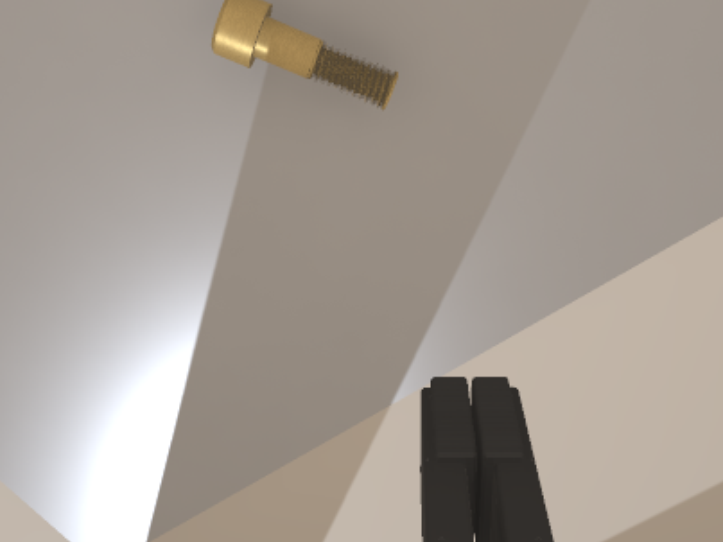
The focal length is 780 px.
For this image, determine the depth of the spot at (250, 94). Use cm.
32 cm.

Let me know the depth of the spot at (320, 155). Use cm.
32.9 cm.

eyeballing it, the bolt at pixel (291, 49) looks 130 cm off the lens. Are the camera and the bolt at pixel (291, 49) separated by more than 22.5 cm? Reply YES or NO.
YES.

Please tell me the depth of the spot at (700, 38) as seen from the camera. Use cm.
30.1 cm.

